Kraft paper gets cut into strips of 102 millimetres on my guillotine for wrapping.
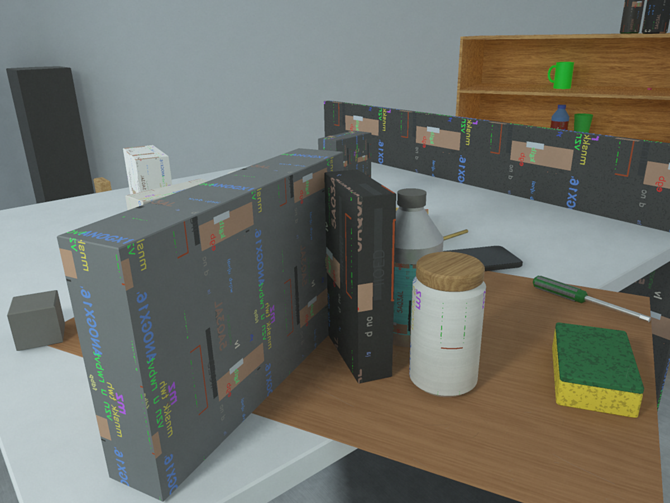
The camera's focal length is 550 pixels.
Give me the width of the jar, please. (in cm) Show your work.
Depth ≈ 49.7 cm
Edges: (411, 321), (482, 327)
Size in pixels = sqrt((482 - 411)^2 + (327 - 321)^2) = 71 px
True size = depth * size in pixels / focal length = 49.7 * 71 / 550 = 6.4 cm
